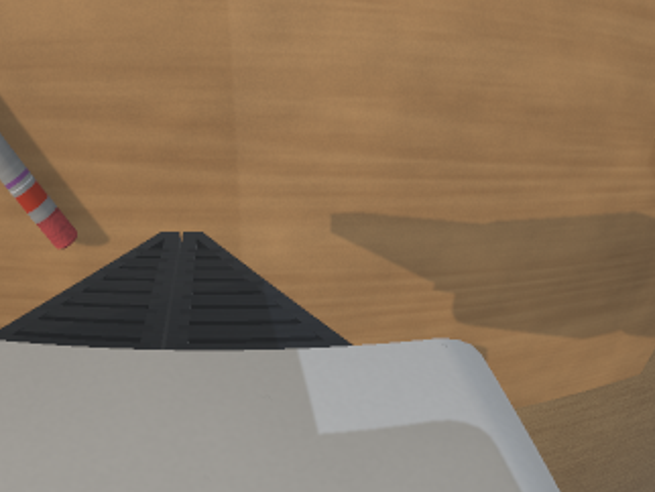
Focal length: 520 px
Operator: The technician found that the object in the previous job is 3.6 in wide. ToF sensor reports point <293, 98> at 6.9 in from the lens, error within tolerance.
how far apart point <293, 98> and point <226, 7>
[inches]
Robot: 1.6 in.
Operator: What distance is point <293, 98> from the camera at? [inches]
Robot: 6.9 in.
